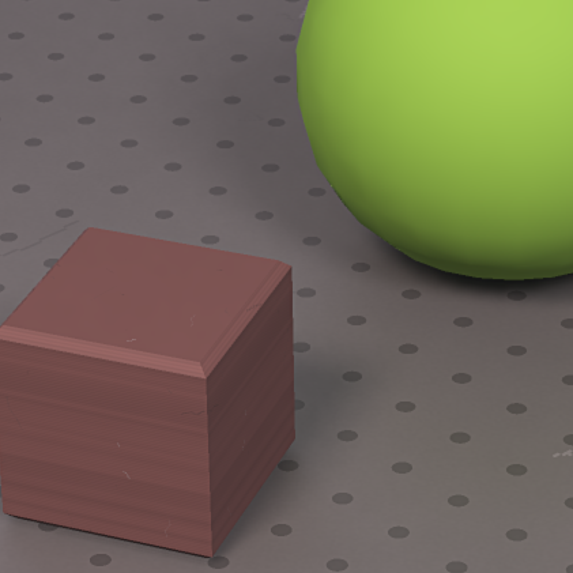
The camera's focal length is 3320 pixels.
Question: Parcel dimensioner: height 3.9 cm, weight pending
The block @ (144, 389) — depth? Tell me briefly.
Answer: Estimated at 45.9 cm.

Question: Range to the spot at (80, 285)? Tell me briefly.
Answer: 47.4 cm or so.

